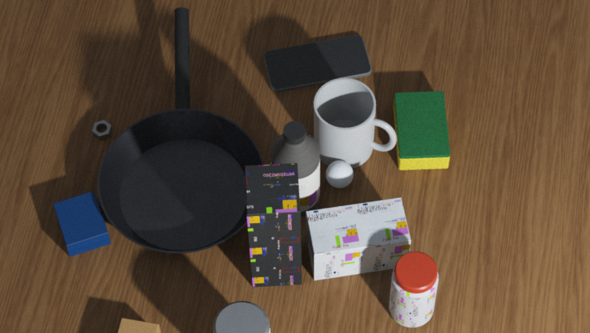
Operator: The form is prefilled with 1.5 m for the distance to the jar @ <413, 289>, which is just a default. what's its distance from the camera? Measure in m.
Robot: 1.88 m
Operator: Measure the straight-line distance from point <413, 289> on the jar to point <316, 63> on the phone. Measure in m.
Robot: 0.47 m
